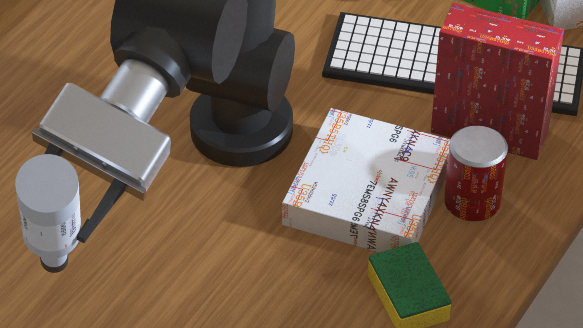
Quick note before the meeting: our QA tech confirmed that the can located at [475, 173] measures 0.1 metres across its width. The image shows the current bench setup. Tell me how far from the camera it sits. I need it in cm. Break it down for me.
Actual size = 10.0 cm, as given
Endpoints: (447, 170), (504, 176)
Size in pixels = sqrt((504 - 447)^2 + (176 - 170)^2) = 57 px
Focal length ≈ 1760 px
Depth = focal length * actual size / size in pixels = 1760 * 10.0 / 57 = 308.8 cm
